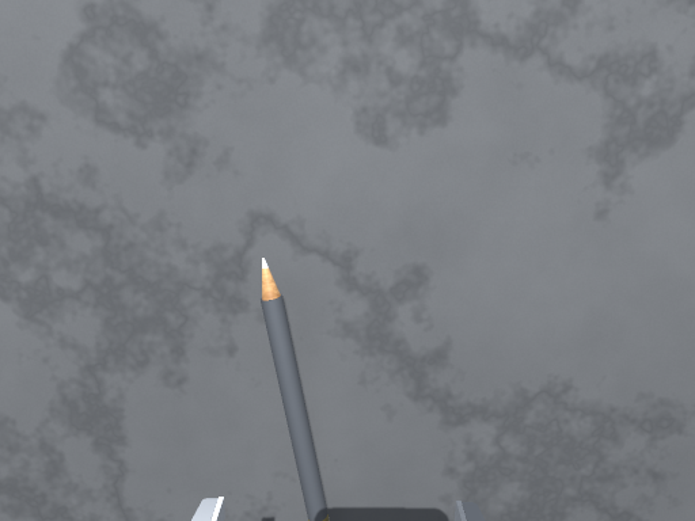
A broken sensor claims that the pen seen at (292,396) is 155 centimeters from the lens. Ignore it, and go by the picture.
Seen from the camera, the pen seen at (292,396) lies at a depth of 20.7 centimeters.
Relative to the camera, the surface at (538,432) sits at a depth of 22.3 centimeters.
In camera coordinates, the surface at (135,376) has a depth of 21.2 centimeters.
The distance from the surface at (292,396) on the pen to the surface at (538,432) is 10.8 centimeters.
